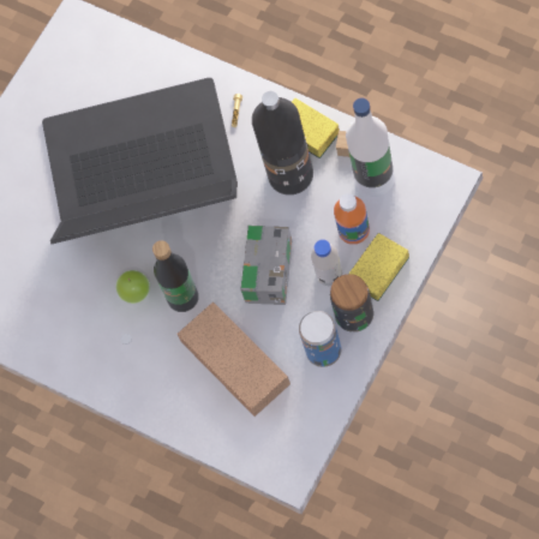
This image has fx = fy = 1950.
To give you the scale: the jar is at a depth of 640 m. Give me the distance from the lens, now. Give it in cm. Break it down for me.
640 m can't be right, so I'll go by the picture.
Real size ≈ 6.9 cm
Edge pixels: (333, 307), (370, 298)
Apparent size = √((370 - 333)² + (307 - 298)²) = 38 px
Depth = focal length · real size / apparent size = 1950 · 6.9 / 38 = 354.1 cm
